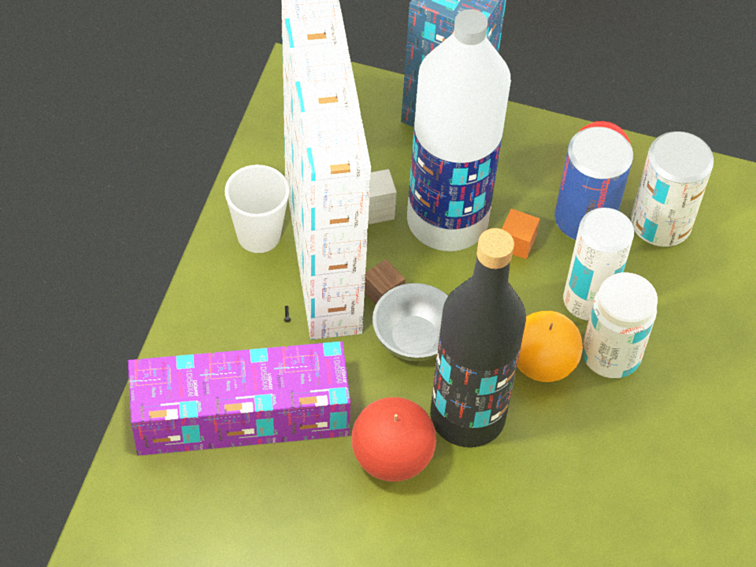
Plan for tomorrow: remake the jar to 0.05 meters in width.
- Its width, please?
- roughly 0.06 meters
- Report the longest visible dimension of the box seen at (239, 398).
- roughly 0.21 meters
